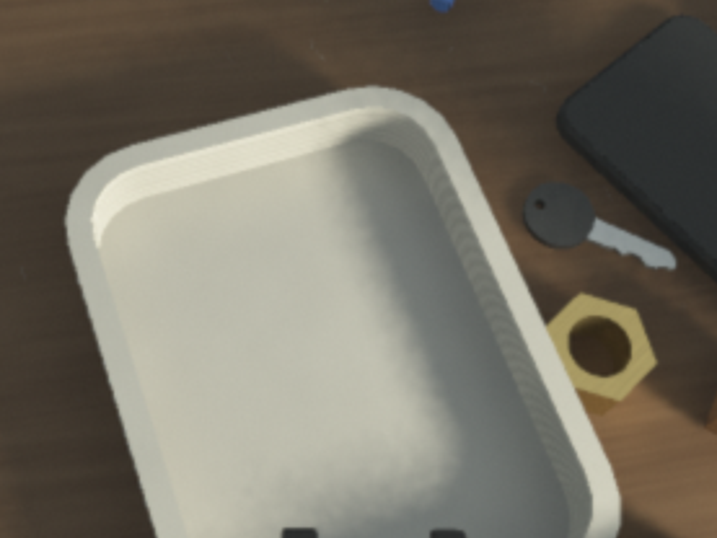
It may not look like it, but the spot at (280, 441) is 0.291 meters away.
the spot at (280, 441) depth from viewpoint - 0.291 meters
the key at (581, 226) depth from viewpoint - 0.331 meters
